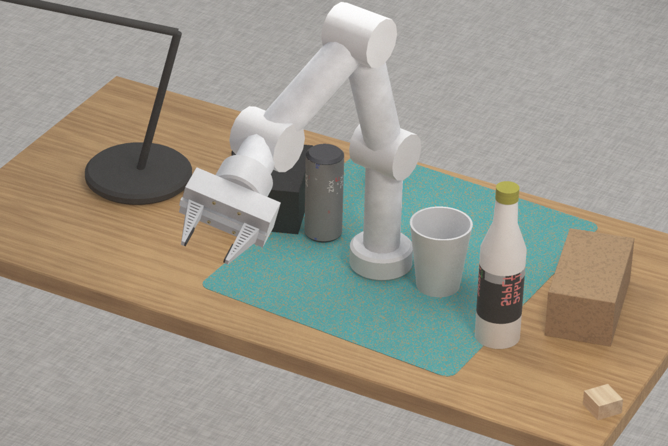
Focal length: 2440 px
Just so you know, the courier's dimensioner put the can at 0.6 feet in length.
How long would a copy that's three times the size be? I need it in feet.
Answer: 1.8
